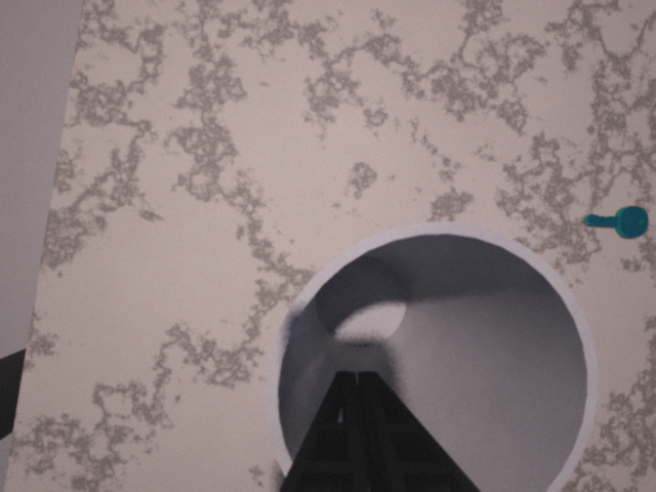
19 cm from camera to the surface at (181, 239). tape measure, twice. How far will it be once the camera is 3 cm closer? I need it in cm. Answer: 16 cm.
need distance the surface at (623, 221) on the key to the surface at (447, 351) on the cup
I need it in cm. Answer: 15.5 cm.
